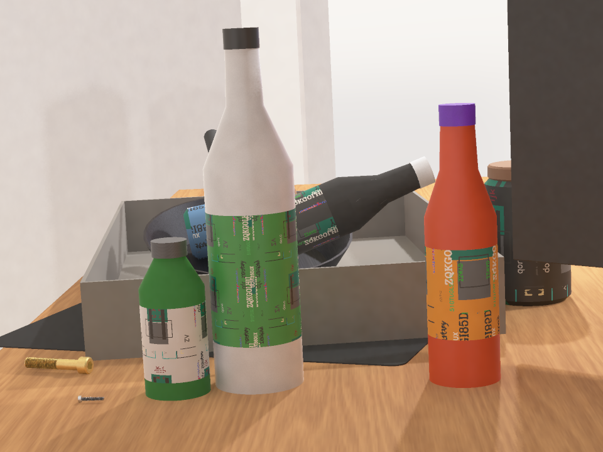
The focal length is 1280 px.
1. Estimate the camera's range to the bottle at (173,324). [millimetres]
roughly 1043 millimetres
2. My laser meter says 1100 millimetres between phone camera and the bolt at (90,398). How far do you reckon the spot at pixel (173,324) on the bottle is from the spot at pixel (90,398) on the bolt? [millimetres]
roughly 100 millimetres
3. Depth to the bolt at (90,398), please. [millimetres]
1100 millimetres
